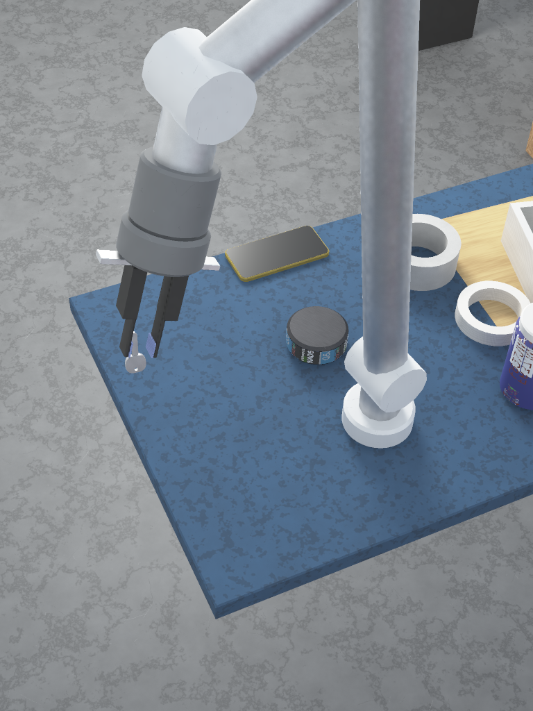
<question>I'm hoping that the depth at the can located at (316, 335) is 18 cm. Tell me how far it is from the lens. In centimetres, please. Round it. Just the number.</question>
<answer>151</answer>
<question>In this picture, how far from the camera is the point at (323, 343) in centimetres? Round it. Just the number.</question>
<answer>150</answer>
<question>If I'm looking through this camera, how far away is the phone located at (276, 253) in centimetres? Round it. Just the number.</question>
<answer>166</answer>
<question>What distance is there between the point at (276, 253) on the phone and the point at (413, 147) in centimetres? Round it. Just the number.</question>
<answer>59</answer>
